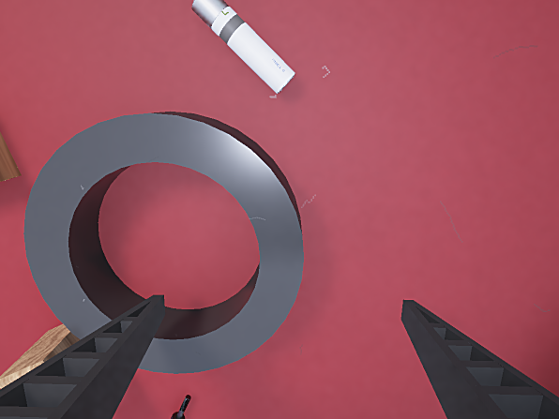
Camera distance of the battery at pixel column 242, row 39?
5.4 inches.
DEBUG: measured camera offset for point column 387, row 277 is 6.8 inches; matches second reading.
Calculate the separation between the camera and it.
6.8 inches.
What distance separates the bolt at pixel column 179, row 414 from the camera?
7.5 inches.
